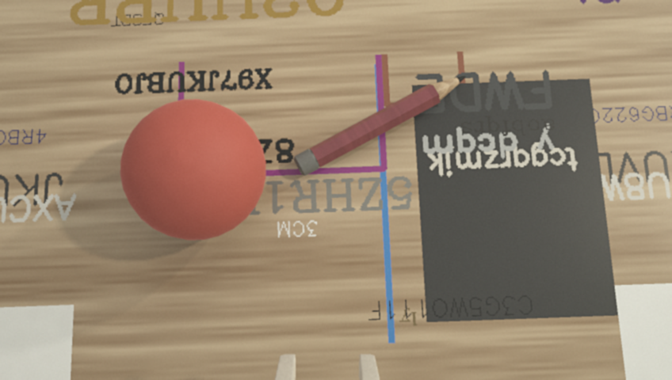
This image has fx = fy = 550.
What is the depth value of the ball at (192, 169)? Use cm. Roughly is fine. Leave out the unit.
19
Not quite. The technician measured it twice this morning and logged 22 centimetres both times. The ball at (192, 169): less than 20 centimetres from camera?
No.
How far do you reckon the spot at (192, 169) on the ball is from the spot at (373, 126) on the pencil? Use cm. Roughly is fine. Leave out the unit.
10
